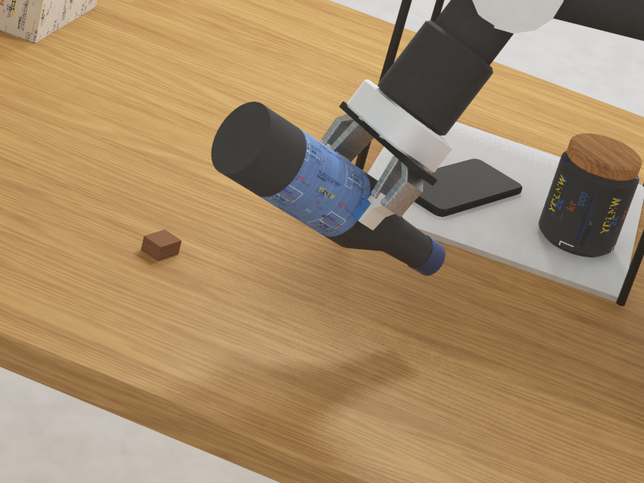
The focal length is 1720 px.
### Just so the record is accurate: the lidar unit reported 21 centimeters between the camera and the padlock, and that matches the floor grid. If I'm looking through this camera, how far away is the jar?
164 centimeters

